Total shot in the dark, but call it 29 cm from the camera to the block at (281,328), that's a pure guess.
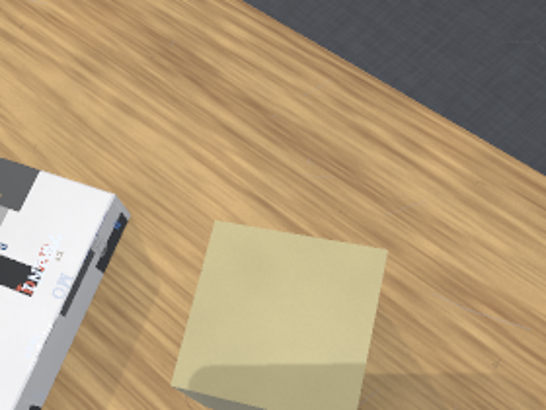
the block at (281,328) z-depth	18 cm
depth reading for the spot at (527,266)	24 cm
